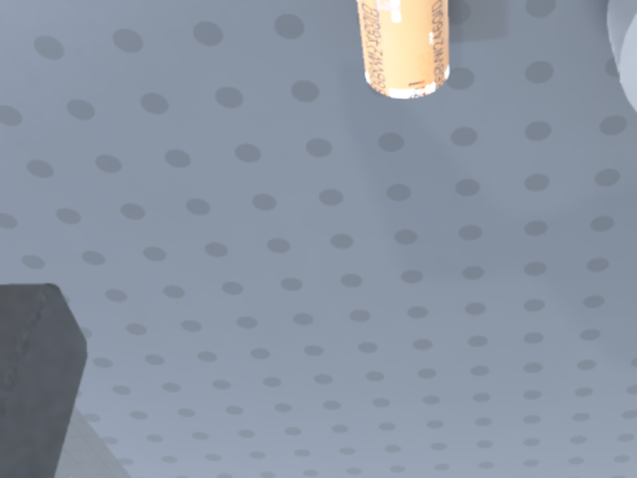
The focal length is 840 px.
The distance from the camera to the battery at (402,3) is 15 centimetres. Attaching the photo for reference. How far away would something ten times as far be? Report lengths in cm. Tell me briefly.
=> Going by the figure you gave, it's 150 centimetres.
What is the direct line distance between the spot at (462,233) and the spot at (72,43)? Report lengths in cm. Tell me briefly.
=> The spot at (462,233) and the spot at (72,43) are 10.5 centimetres apart.
